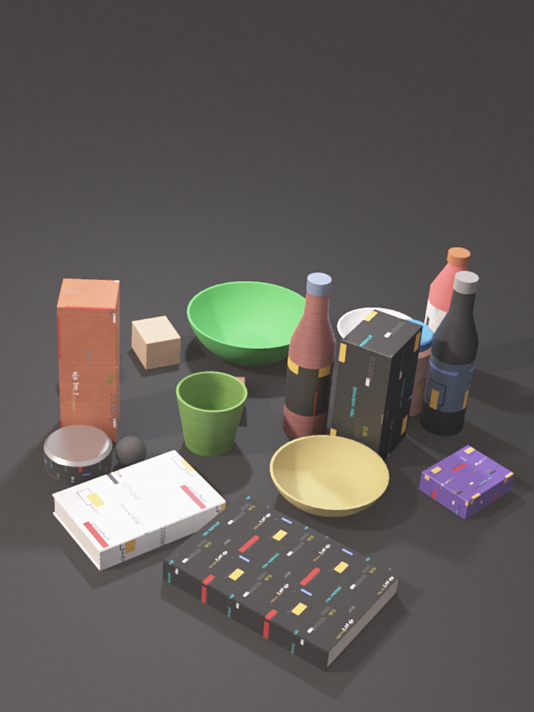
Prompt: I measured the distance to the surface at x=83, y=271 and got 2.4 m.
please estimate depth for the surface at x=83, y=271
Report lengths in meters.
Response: 2.4 m

